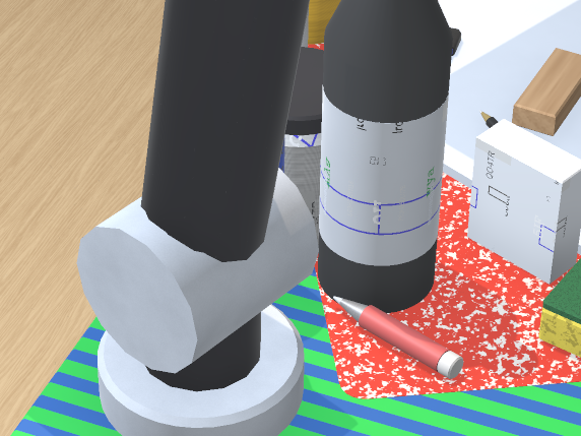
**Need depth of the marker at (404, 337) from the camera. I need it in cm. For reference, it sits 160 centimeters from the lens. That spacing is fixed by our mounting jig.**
160 centimeters

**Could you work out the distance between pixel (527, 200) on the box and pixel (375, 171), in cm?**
16.8 centimeters

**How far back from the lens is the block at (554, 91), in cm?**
184.9 centimeters

